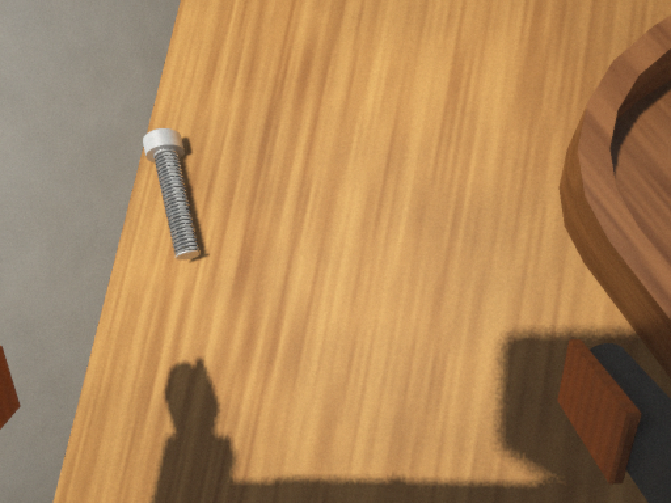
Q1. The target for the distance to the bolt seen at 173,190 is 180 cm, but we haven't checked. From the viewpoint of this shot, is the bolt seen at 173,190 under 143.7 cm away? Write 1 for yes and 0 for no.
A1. 1

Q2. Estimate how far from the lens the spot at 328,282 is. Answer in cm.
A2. 15.2 cm

